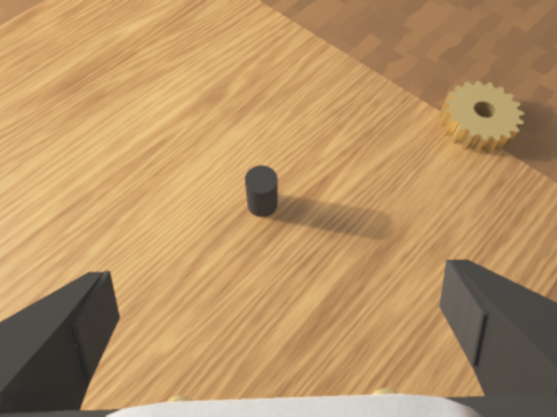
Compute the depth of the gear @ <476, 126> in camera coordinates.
Roughly 27 centimetres.
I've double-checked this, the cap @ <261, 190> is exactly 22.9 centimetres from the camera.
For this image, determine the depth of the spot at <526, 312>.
Roughly 10.2 centimetres.
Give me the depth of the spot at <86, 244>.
Roughly 24.3 centimetres.
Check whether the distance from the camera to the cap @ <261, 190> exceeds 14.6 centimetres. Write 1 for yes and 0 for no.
1
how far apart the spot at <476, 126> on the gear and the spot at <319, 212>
Roughly 10.5 centimetres.
